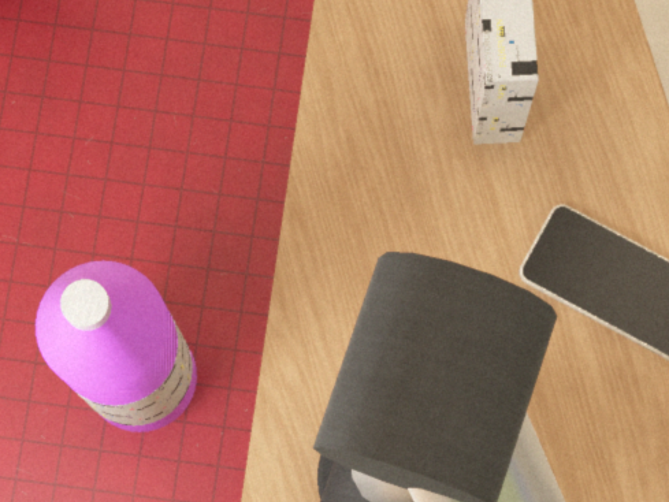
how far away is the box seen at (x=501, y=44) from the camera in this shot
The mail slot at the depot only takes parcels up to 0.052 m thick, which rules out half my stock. about 1.38 m
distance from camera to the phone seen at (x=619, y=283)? about 1.51 m
